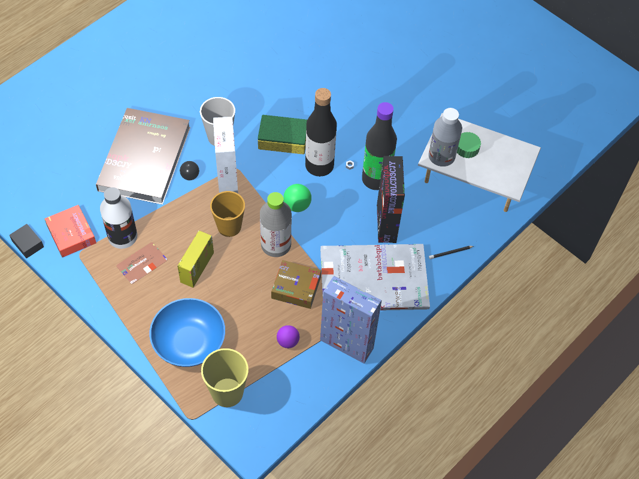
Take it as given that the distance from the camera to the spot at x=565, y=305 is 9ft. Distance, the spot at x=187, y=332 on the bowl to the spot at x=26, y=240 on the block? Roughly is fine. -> 1ft
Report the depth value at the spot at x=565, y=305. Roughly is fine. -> 9ft
